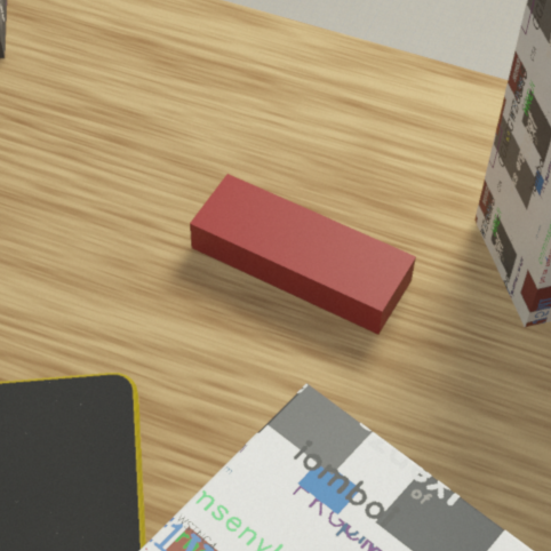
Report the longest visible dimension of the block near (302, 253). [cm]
10.1

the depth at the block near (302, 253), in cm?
55.5

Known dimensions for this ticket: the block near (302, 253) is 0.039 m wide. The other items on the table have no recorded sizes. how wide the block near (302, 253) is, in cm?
3.9

